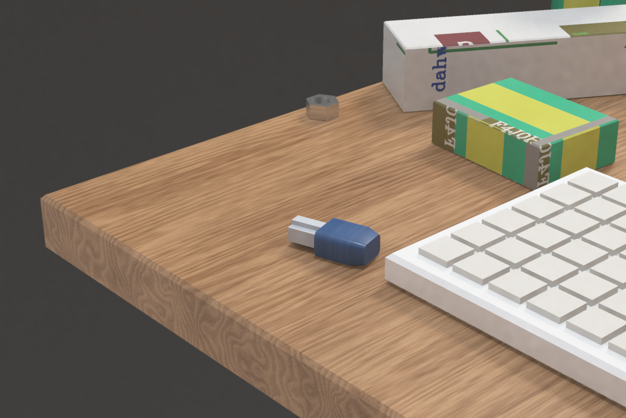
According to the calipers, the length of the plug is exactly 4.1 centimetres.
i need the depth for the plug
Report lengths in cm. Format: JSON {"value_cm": 54.2}
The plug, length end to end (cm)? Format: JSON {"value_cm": 4.1}
